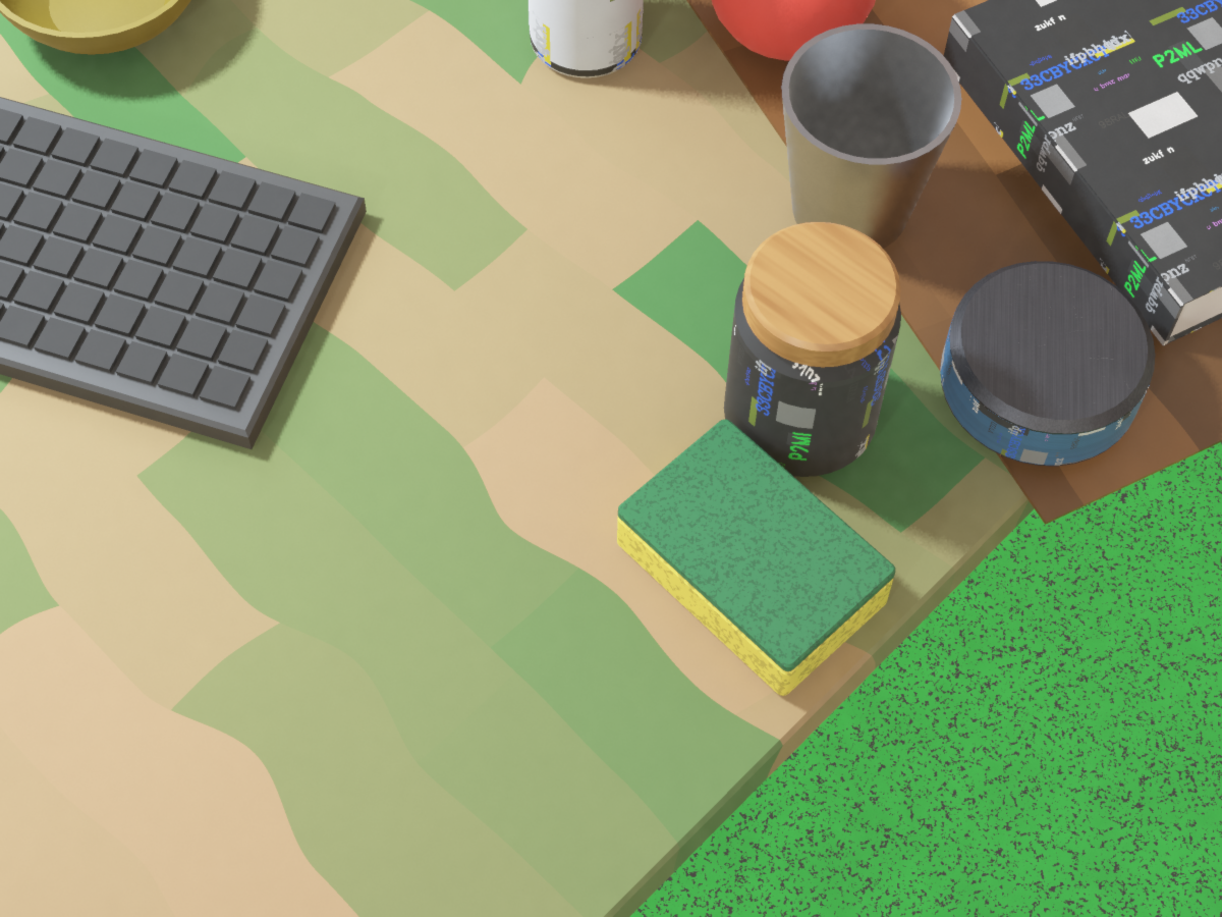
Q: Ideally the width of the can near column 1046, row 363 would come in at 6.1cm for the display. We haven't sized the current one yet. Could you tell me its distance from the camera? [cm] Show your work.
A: Real span: about 8.3 cm
Opposite edges: (948, 334), (1144, 393)
Span in pixels = sqrt((1144 - 948)^2 + (393 - 334)^2) = 205 px
Focal length: about 2060 px
Distance from the camera = focal length * real span / span in pixels = 2060 * 8.3 / 205 = 83.4 cm
